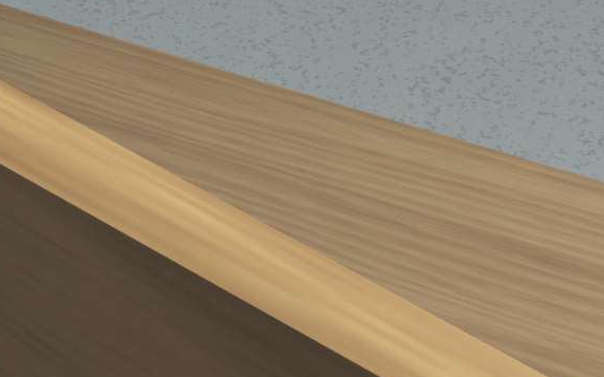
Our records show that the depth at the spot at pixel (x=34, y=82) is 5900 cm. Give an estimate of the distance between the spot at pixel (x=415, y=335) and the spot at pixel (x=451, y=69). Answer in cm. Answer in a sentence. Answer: The distance is about 183.3 cm.
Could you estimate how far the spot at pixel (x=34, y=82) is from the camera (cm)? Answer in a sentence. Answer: About 110.6 cm, going by the photo. Is 5900 cm a typo?
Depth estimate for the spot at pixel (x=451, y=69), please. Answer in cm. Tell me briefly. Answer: About 251.8 cm from the camera.
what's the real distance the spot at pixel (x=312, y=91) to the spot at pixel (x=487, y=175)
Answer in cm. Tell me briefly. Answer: approx 142.6 cm
